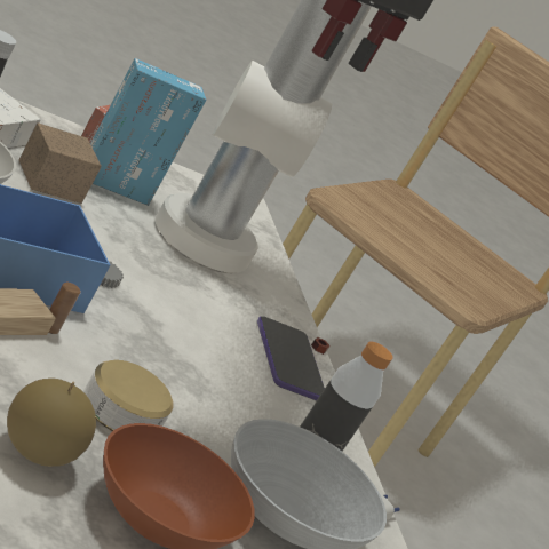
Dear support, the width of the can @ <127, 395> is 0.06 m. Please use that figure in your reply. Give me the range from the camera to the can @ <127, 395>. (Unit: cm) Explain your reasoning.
Actual span ≈ 6.0 cm (from the question)
Edge pixels: (91, 378), (165, 421)
Apparent span = √((165 − 91)² + (421 − 378)²) = 86 px
Focal length ≈ 1340 px
Distance from the camera = focal length × actual span / apparent span = 1340 × 6.0 / 86 = 93.5 cm
